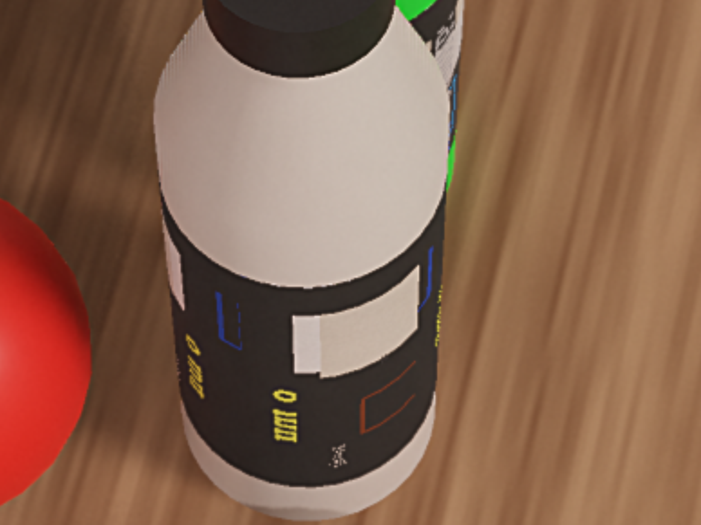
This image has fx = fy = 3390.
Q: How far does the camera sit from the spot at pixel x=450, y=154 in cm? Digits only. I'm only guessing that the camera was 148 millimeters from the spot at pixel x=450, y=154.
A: 66.3
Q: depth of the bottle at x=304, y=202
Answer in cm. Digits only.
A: 53.8
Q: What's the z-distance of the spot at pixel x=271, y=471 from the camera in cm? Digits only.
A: 62.1
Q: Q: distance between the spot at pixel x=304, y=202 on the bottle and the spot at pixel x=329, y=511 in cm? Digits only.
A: 11.3
